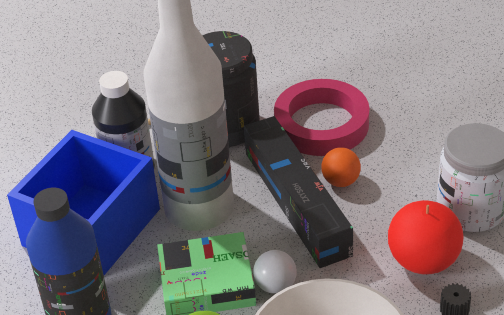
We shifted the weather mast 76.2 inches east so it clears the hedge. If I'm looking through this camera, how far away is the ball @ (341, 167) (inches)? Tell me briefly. About 45.8 inches.
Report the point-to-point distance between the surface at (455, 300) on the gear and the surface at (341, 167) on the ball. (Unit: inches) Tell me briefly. It comes to 8 inches.
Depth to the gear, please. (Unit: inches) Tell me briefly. 40.9 inches or so.
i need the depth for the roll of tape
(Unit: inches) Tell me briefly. The roll of tape sits about 50.8 inches away.
